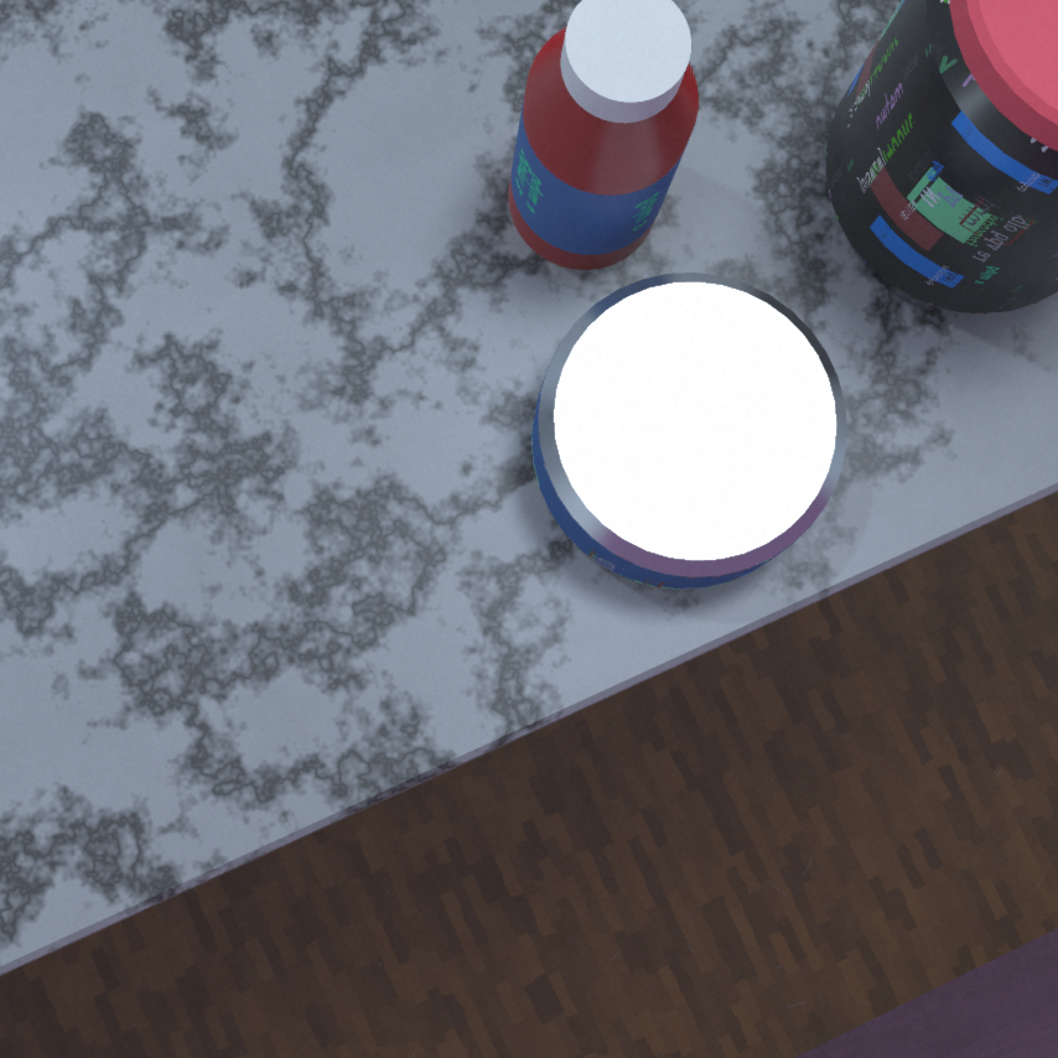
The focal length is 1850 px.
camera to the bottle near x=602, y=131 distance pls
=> 45.2cm.
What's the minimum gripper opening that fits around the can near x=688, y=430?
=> 8.7cm.
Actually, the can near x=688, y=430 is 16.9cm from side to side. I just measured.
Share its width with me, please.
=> 16.9cm.
